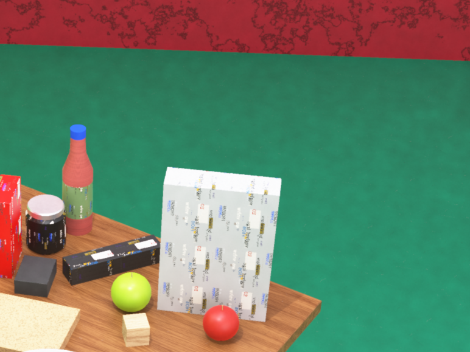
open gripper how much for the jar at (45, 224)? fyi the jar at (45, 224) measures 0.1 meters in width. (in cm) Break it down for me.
True size = 10.0 cm (your figure)
There's nothing to calculate: the width is 10.0 cm.
